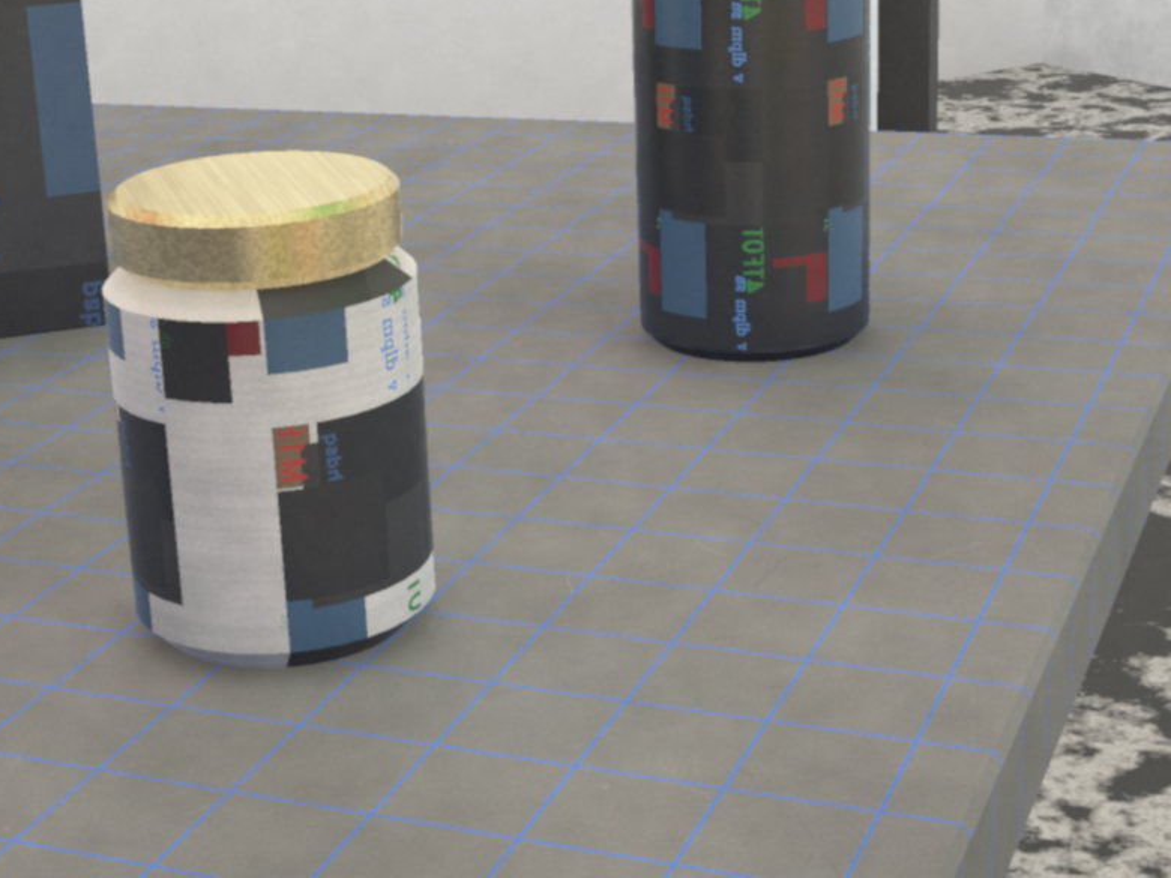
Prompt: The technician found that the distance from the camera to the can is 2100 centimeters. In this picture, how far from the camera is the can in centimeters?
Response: That 2100 centimeters doesn't fit this picture. I'd estimate 63.4 centimeters.

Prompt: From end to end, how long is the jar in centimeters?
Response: 10.7 centimeters

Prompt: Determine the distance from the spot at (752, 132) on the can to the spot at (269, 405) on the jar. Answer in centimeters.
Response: 22.3 centimeters

